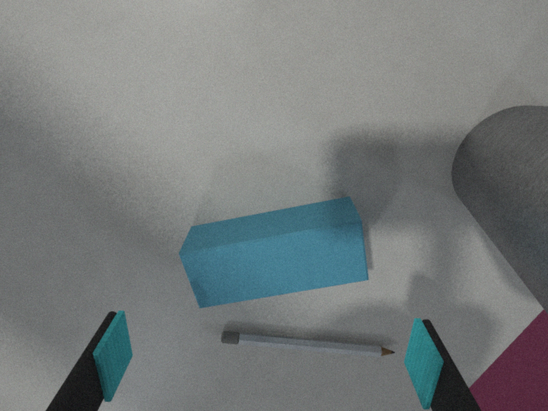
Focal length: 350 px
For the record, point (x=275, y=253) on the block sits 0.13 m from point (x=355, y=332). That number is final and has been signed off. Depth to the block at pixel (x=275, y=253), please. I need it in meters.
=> 0.217 m
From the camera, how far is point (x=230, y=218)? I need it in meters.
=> 0.251 m
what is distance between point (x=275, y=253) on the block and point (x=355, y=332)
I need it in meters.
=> 0.13 m
